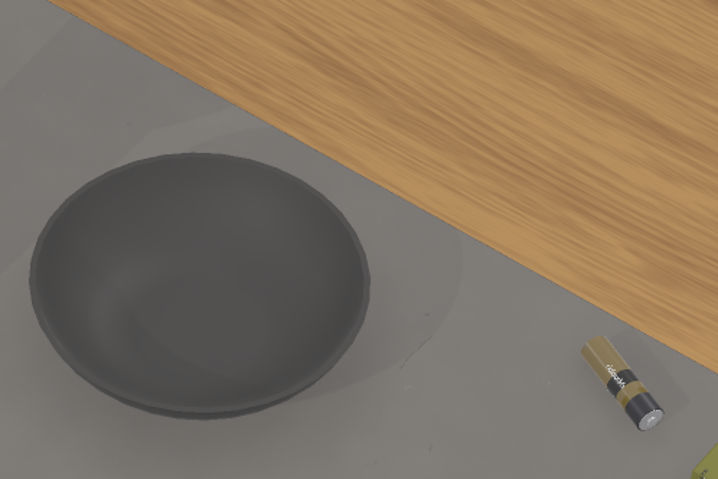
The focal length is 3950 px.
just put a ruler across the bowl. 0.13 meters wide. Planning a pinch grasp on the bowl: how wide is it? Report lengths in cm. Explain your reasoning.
Physical size ≈ 13.0 cm (given)
No estimate is needed, so the answer is 13.0 cm.
